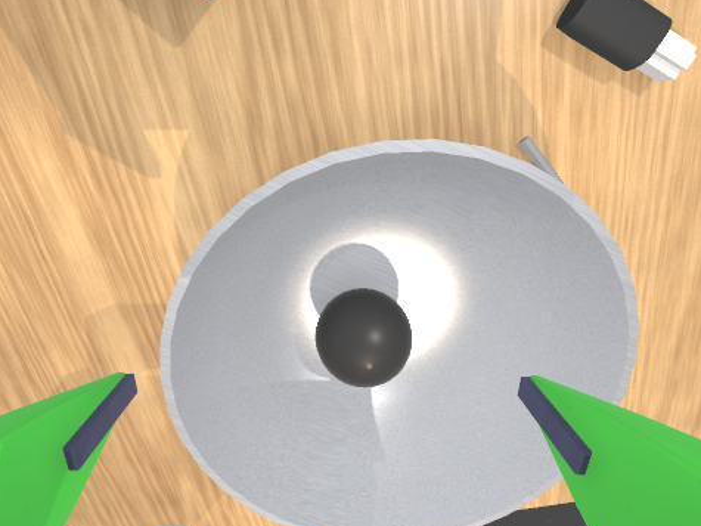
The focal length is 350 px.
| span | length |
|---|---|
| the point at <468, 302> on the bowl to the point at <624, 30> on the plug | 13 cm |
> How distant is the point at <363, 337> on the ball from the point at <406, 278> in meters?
0.051
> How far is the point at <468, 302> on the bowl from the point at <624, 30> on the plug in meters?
0.13
